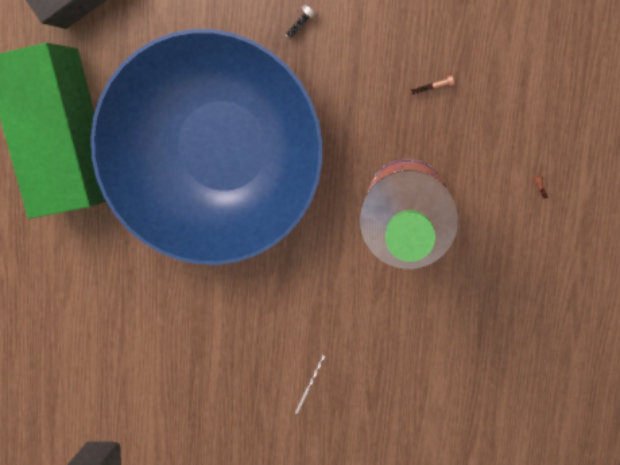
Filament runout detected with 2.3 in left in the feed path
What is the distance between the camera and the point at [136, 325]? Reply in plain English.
Roughly 27.1 in.
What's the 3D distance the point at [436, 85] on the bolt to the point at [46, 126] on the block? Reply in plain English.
About 12.8 in, straight-line.
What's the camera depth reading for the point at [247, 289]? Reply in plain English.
Around 26.3 in.
